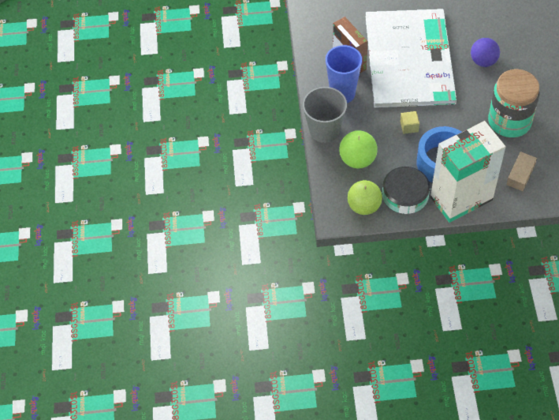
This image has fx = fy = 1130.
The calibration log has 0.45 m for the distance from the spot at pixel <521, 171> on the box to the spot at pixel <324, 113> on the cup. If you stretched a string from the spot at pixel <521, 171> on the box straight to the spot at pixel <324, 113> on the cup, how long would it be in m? 0.45 m
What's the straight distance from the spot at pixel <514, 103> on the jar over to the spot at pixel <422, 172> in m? ~0.24 m
